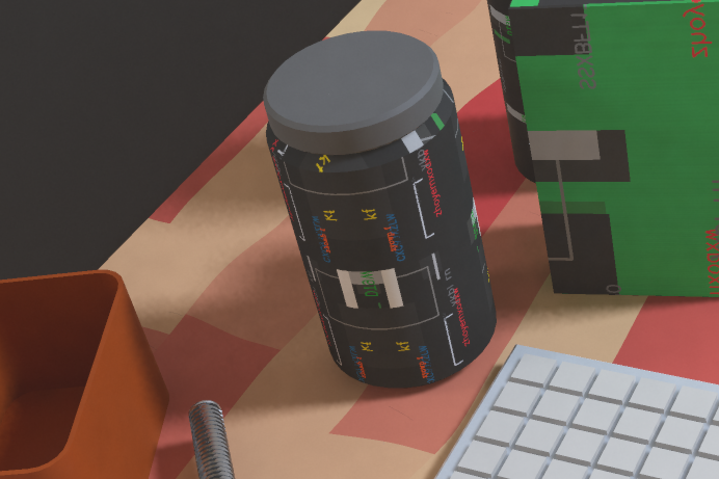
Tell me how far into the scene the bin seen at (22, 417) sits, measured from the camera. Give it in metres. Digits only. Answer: 0.739
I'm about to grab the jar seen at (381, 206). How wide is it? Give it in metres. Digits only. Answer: 0.081
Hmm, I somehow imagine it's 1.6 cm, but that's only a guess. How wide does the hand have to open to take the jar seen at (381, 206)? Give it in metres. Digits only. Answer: 0.081
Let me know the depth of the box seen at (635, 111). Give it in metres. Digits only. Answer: 0.653
